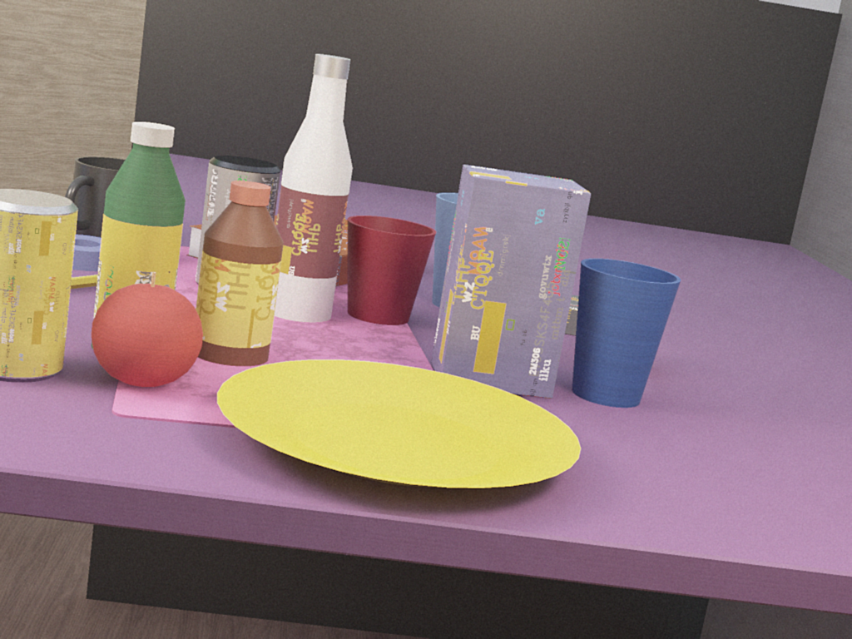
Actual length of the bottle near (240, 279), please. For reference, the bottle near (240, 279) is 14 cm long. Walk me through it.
Real span = 14.0 cm (from the question)
No estimate is needed, so the answer is 14.0 cm.
